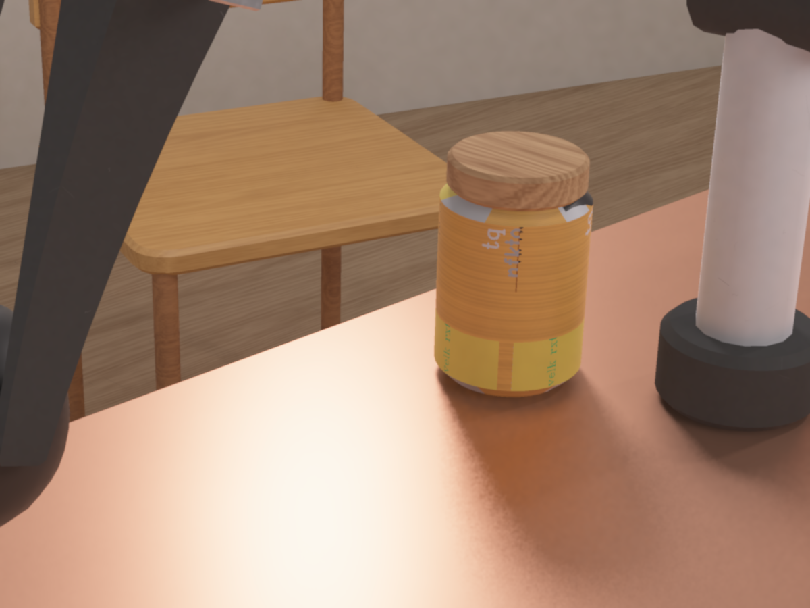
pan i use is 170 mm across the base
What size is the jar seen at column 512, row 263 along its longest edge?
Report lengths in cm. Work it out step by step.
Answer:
Depth ≈ 77.6 cm
Edges: (504, 395), (520, 132)
Span in the image = √((520 − 504)² + (395 − 132)²) = 263 px
Focal length ≈ 1780 px
Physical span = depth × span in the image ÷ focal length = 77.6 × 263 ÷ 1780 = 11.5 cm
